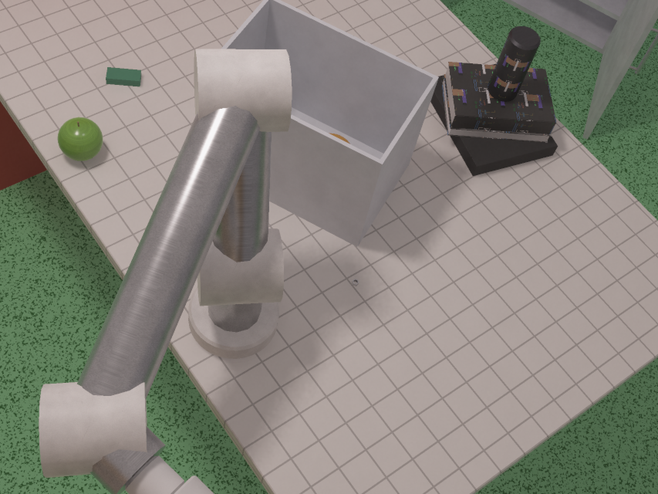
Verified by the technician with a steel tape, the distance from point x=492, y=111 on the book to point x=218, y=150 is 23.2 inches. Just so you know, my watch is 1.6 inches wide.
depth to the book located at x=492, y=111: 56.3 inches
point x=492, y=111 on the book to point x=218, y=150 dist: 23.2 inches
